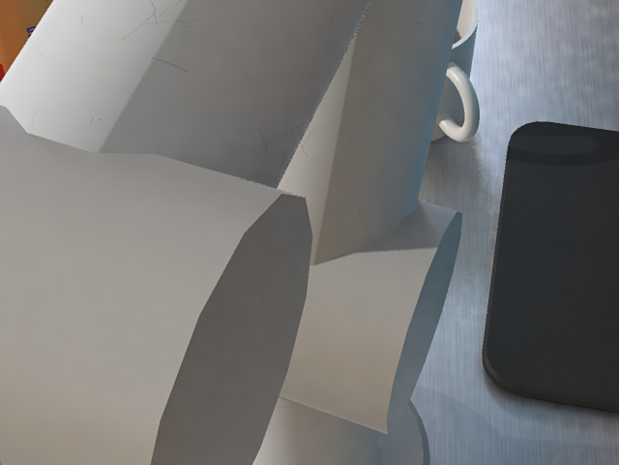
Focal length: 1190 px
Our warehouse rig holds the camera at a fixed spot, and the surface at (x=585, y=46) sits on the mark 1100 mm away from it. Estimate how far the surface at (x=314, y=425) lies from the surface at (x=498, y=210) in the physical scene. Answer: 367 mm
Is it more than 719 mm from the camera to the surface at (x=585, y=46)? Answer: yes
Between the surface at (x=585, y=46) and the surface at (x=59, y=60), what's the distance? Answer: 821 mm
